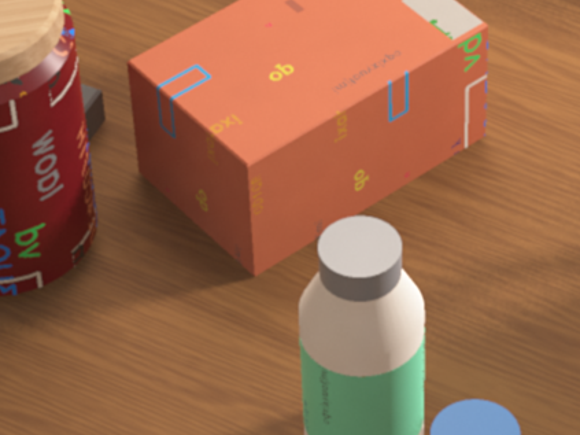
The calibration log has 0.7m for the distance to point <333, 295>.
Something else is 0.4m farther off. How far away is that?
1.1m
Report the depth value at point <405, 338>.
around 0.706m
